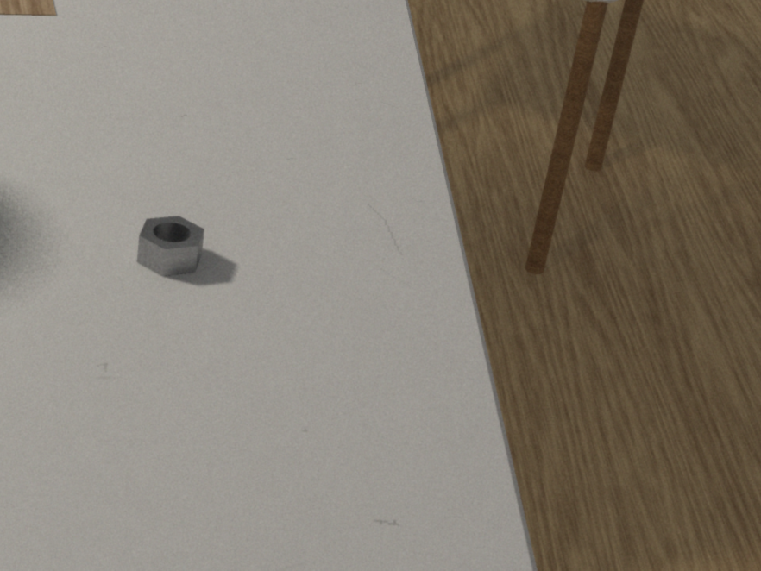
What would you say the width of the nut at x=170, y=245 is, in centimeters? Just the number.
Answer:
2
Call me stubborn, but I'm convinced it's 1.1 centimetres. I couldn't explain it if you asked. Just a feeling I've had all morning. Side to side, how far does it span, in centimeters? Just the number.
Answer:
2
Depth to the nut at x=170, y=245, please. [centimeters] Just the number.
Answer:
51.1
